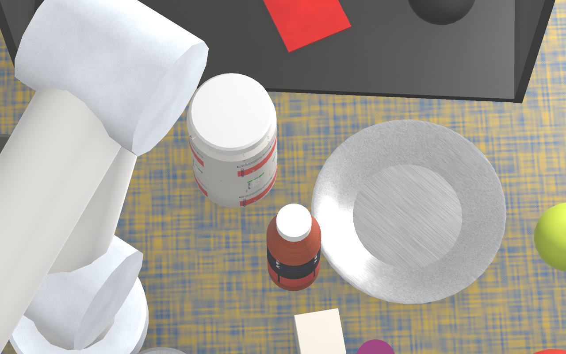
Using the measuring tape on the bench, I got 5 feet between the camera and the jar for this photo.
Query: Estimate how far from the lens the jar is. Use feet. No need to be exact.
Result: 5 feet
